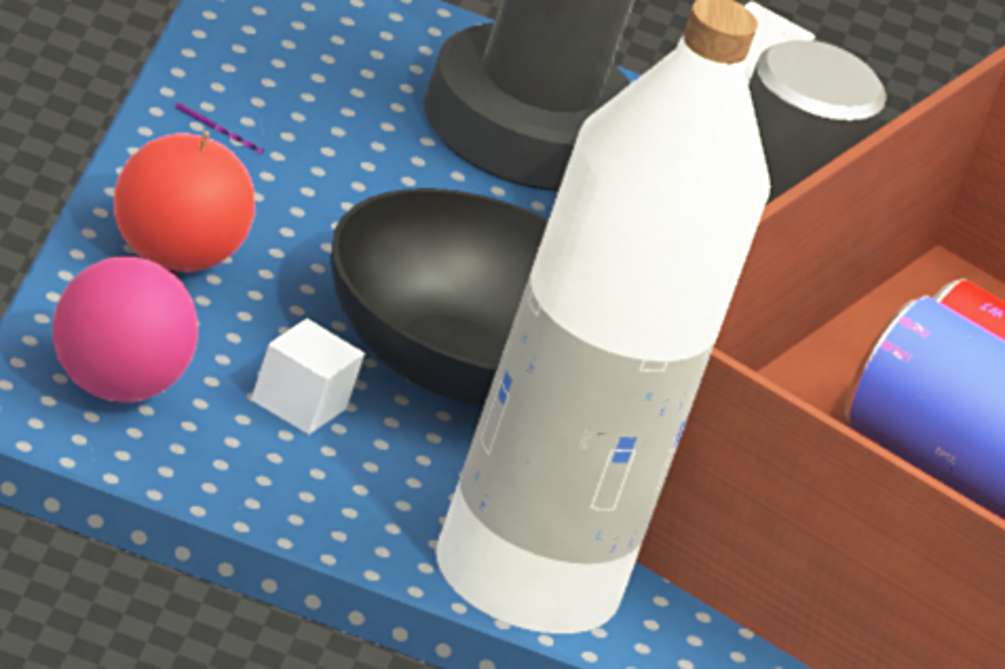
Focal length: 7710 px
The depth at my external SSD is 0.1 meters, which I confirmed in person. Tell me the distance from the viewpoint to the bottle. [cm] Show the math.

Physical size ≈ 8.8 cm
Edges: (528, 279), (713, 344)
Apparent size = sqrt((713 - 528)^2 + (344 - 279)^2) = 196 px
Depth = focal length * physical size / apparent size = 7710 * 8.8 / 196 = 346.2 cm
